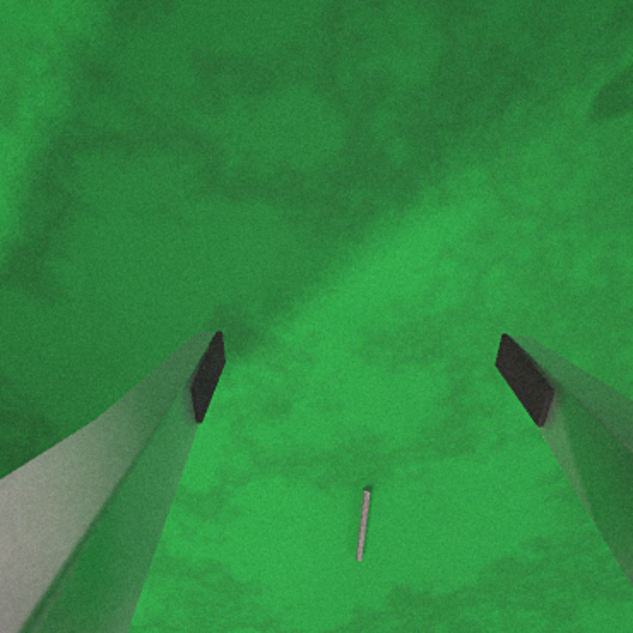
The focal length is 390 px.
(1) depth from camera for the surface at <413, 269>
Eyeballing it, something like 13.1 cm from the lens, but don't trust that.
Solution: 17.1 cm
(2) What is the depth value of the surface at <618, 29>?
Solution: 12.8 cm
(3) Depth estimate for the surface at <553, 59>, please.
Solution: 13.2 cm
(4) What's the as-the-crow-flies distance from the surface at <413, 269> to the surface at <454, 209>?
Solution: 3 cm
